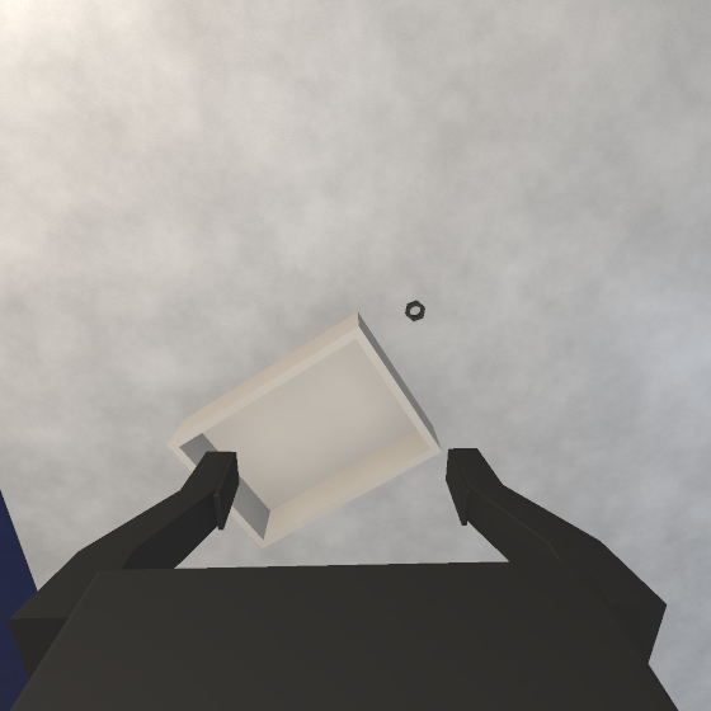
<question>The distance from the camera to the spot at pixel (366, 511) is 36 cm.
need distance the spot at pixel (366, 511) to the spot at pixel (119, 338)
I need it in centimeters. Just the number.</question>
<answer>22</answer>
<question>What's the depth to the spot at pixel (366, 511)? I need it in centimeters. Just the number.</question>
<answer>36</answer>
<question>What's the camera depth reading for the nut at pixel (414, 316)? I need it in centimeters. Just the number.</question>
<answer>30.1</answer>
